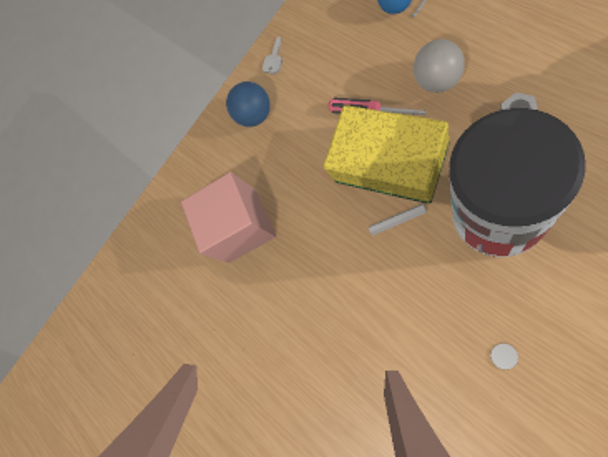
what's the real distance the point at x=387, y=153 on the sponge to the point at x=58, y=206 About 61.5in.
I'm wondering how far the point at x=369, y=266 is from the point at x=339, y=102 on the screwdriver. About 6.1in.
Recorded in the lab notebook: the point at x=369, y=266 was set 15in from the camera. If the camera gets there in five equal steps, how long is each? 3in.
